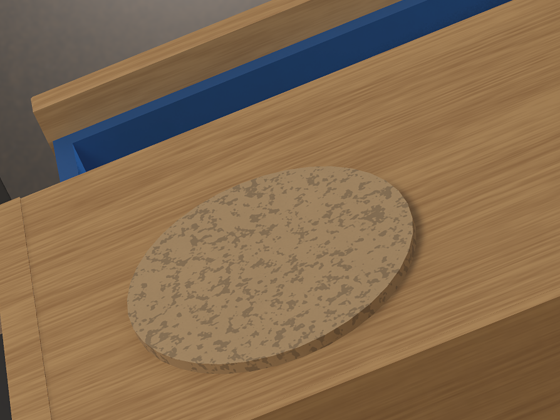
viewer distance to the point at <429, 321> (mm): 488
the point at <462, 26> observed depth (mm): 611
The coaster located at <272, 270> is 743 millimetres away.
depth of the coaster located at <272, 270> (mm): 743
